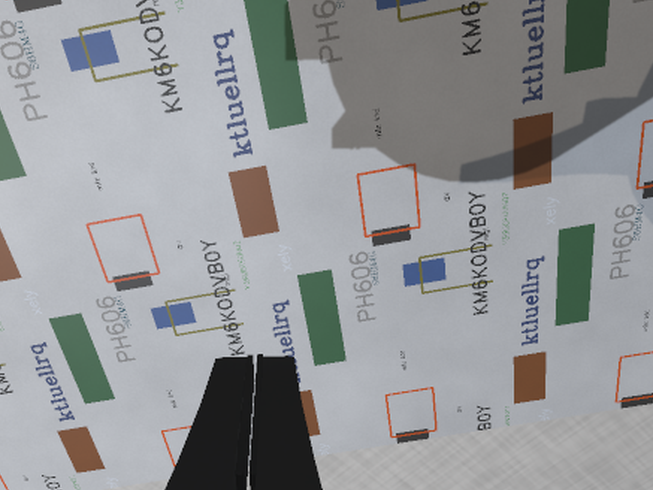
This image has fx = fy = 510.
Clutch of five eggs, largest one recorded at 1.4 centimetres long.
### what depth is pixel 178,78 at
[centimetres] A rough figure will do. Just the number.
15

